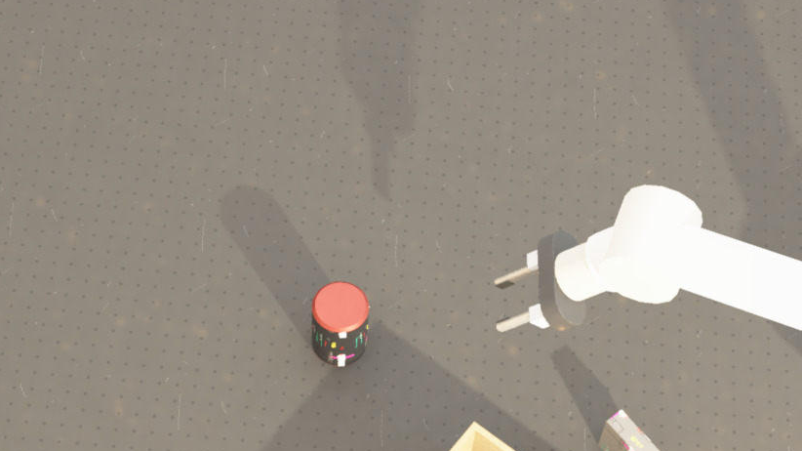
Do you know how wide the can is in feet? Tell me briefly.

I'd estimate 0.2 feet.

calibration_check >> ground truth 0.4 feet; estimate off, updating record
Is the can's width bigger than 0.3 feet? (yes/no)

Yes

